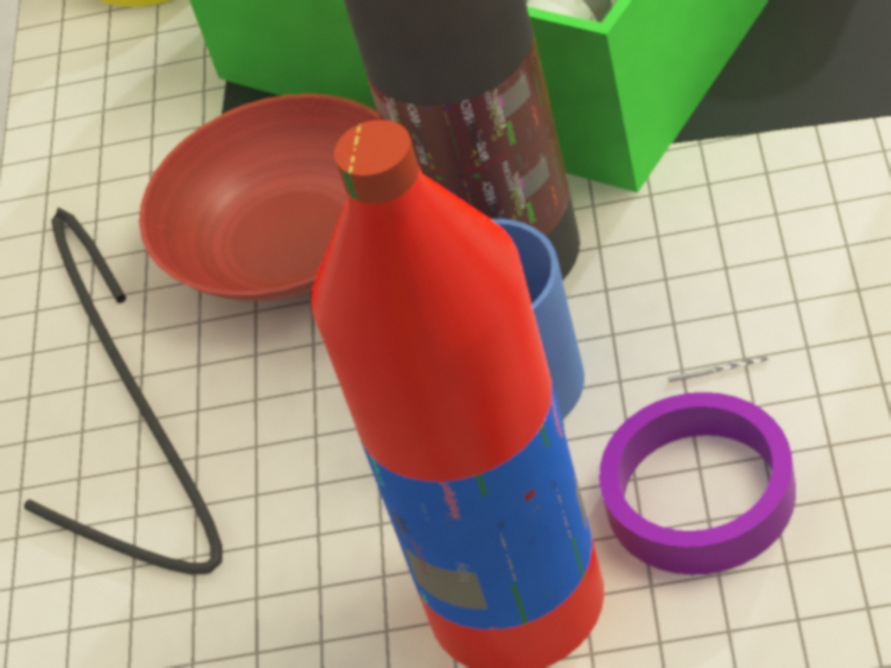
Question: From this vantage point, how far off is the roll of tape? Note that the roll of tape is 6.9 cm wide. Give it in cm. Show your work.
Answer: Actual size = 6.9 cm, as given
Edge pixels: (604, 502), (793, 464)
Size in the image = √((793 − 604)² + (502 − 464)²) = 193 px
Focal length ≈ 2170 px
Distance from the camera = focal length × actual size / size in the image = 2170 × 6.9 / 193 = 77.6 cm
